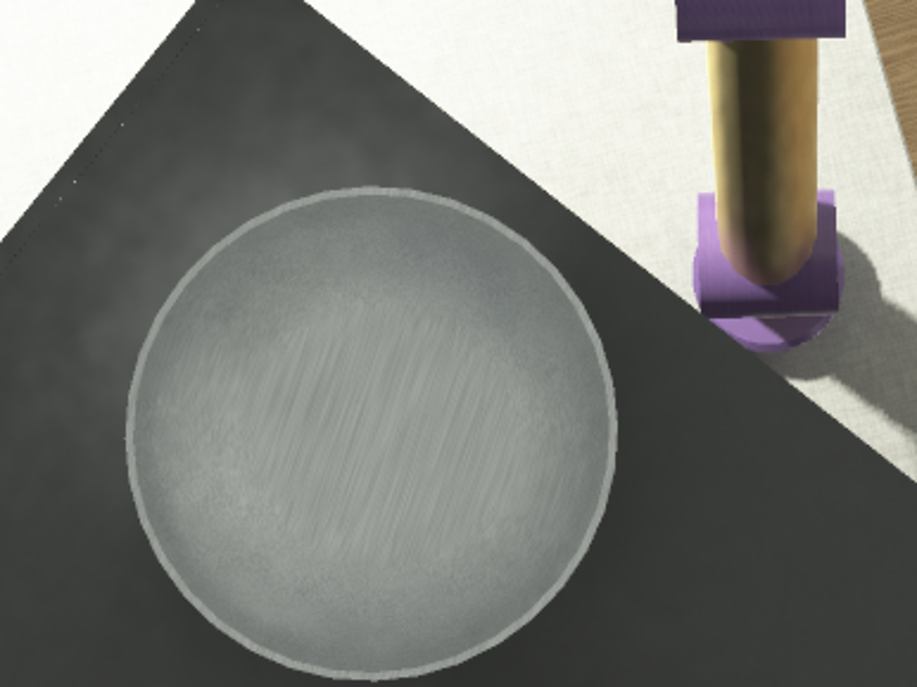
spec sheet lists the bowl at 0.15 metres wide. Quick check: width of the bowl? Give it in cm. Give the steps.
Real size ≈ 15.0 cm (from the question)
There's nothing to calculate: the width is 15.0 cm.
